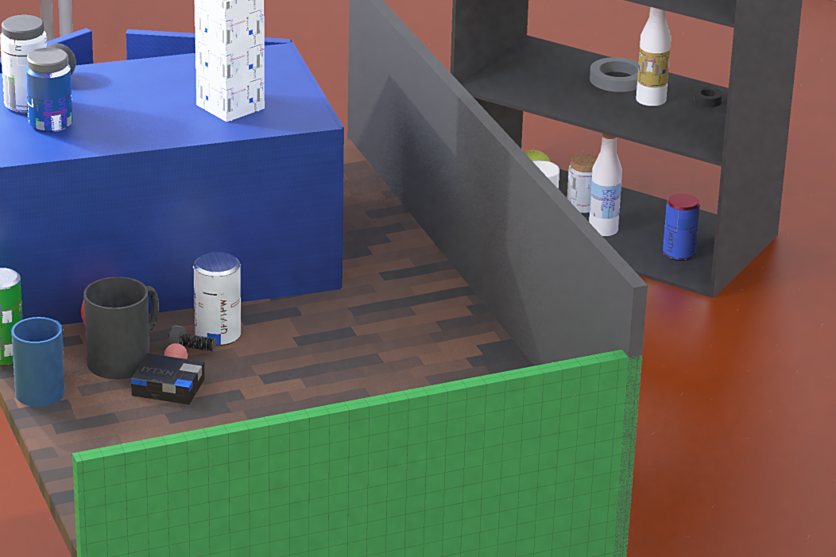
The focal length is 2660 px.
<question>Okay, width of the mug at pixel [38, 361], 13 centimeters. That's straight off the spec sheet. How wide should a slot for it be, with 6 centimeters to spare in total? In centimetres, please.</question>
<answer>19 centimeters</answer>
